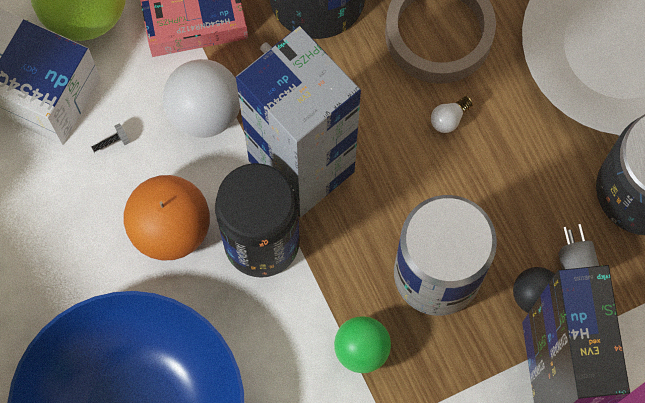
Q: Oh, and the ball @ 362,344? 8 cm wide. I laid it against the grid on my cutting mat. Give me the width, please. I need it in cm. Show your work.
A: Real size ≈ 8.0 cm (given)
Answer: 8.0 cm
